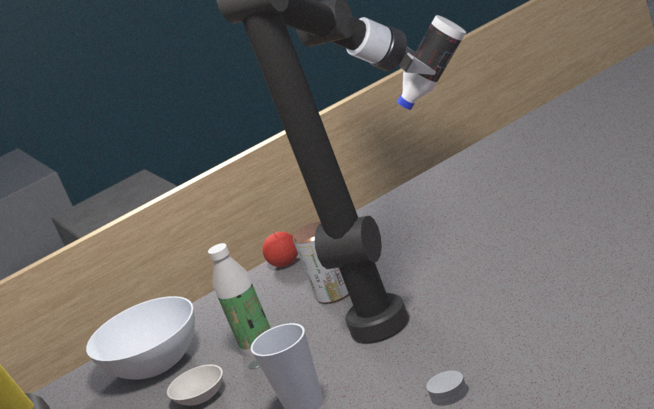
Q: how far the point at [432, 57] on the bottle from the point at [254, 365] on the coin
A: 2.2 feet
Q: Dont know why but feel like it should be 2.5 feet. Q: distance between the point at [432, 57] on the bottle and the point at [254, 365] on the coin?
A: 2.2 feet
